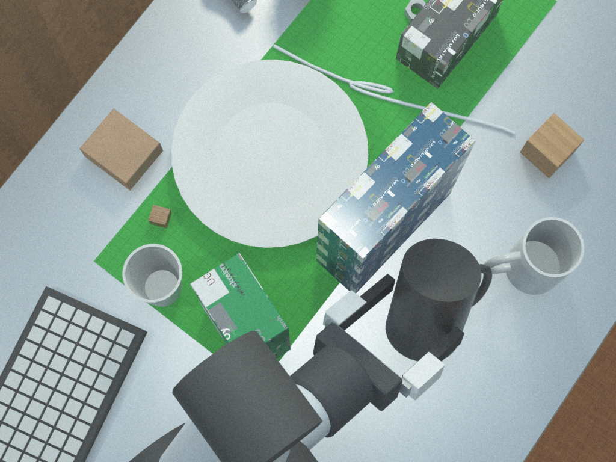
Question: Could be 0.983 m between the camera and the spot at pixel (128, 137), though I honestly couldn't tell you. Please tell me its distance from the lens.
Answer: 1.301 m.

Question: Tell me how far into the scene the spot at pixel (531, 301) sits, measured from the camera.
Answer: 1.29 m.

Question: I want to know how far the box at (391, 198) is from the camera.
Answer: 1.105 m.

